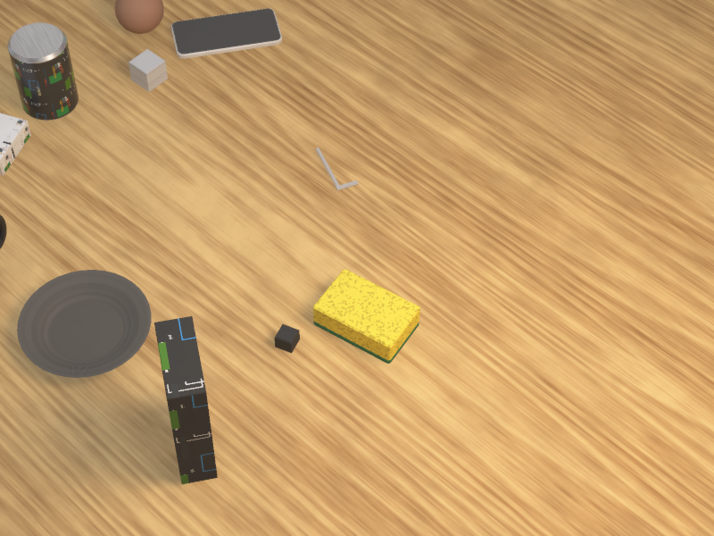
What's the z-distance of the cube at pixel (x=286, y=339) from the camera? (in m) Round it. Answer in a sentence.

Measured from the camera, the cube at pixel (x=286, y=339) is 1.5 m away.

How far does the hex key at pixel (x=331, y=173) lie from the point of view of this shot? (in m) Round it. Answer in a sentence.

The distance between the lens and the hex key at pixel (x=331, y=173) is 1.7 m.

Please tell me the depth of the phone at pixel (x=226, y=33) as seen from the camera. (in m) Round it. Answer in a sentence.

Seen from the camera, the phone at pixel (x=226, y=33) lies at a depth of 1.9 m.

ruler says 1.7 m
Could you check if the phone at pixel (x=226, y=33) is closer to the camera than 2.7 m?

Yes.

